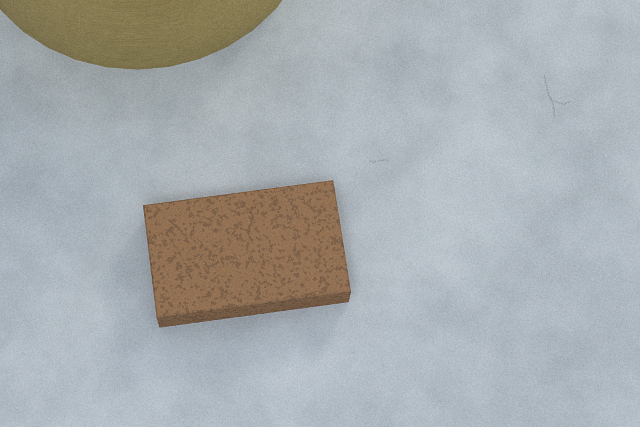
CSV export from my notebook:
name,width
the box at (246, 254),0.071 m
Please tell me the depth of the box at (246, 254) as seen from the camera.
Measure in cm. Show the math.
True size = 7.1 cm (as stated)
Edges: (239, 193), (255, 314)
Size in pixels = √((255 − 239)² + (314 − 193)²) = 122 px
Focal length ≈ 1610 px
Distance from the camera = focal length × true size / size in pixels = 1610 × 7.1 / 122 = 93.7 cm
